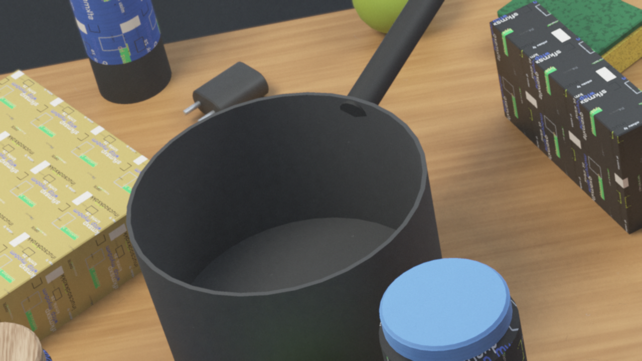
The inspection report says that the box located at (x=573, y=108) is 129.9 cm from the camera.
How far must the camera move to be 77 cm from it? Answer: 52.9 cm
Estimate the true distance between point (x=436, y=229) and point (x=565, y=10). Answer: 25.7 cm
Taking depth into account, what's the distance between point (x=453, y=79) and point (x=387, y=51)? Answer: 15.7 cm
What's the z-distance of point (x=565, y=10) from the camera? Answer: 144.2 cm
